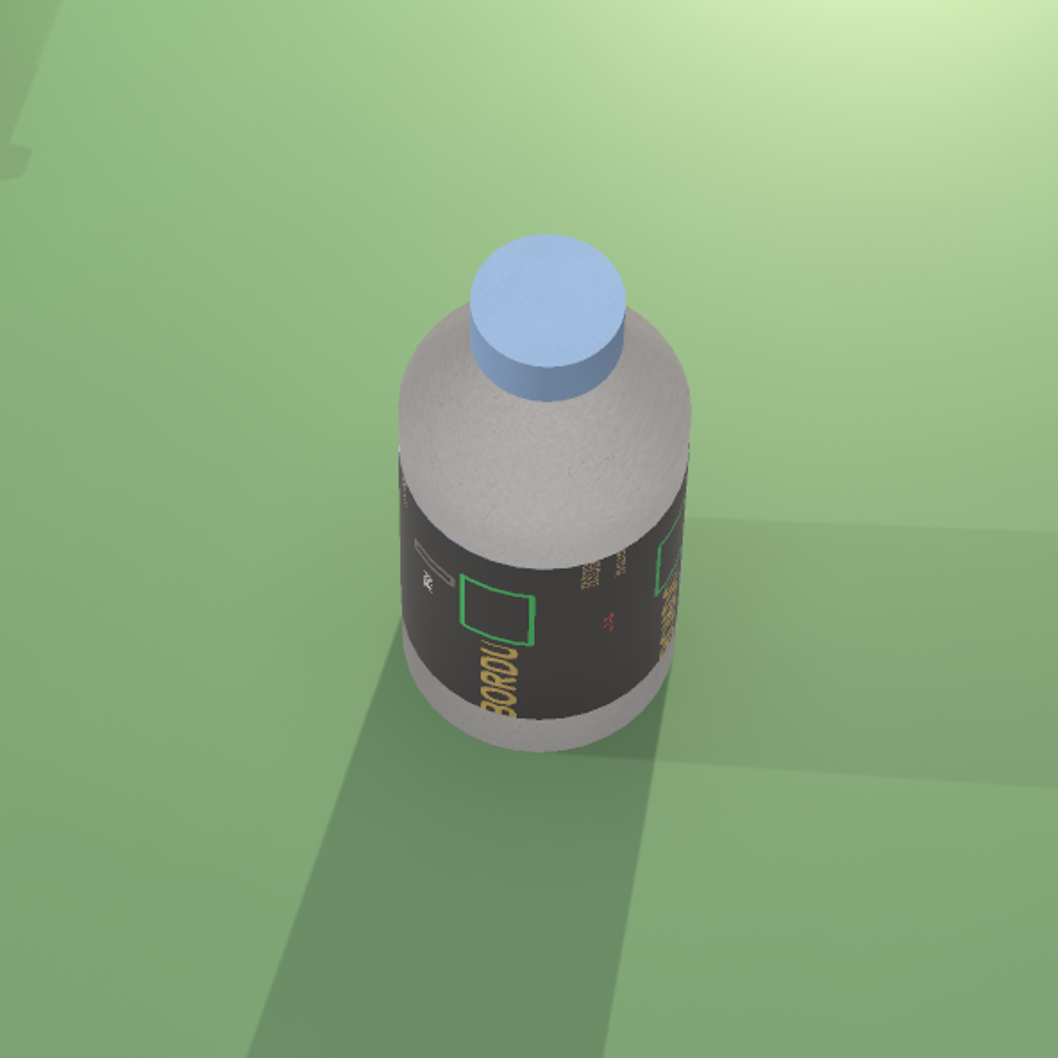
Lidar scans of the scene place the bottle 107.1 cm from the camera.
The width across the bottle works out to 5.7 cm.
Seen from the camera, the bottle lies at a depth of 107.1 cm.
